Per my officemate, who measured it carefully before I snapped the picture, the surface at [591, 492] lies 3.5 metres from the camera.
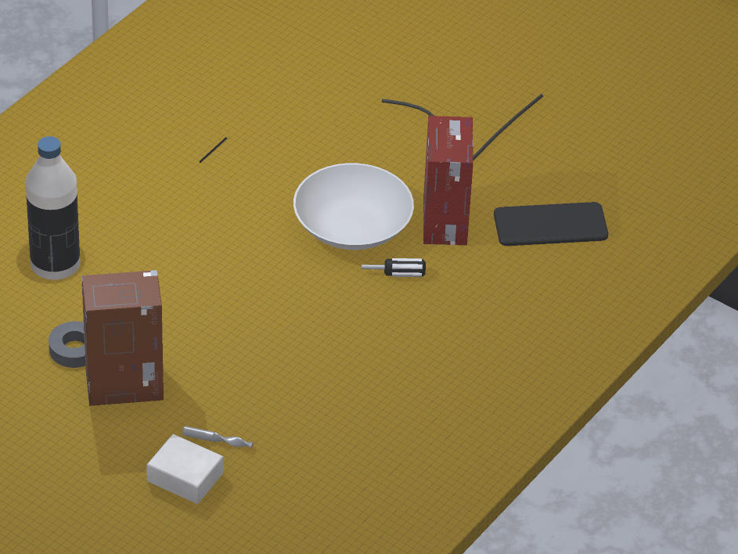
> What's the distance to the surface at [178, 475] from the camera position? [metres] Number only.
2.86
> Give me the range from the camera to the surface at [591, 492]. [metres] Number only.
3.5
